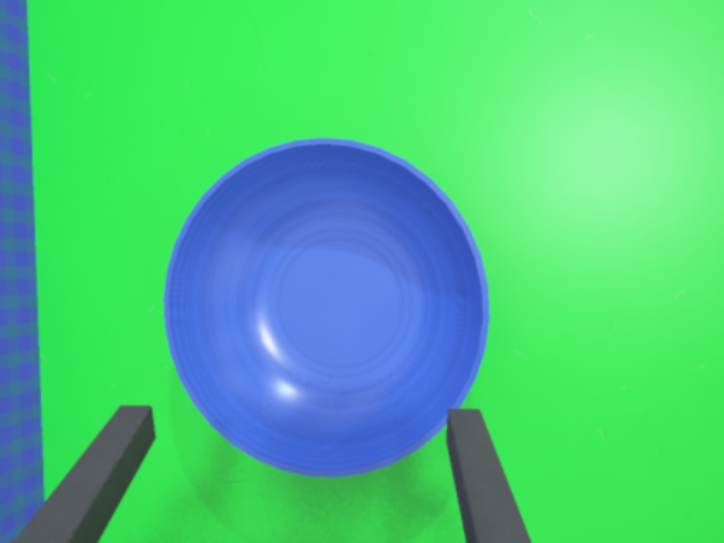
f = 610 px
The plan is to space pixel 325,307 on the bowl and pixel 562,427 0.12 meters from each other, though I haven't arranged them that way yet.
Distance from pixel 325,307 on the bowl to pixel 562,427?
Roughly 0.135 meters in a straight line.
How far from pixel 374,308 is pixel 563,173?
About 0.118 meters.
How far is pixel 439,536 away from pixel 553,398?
0.095 meters
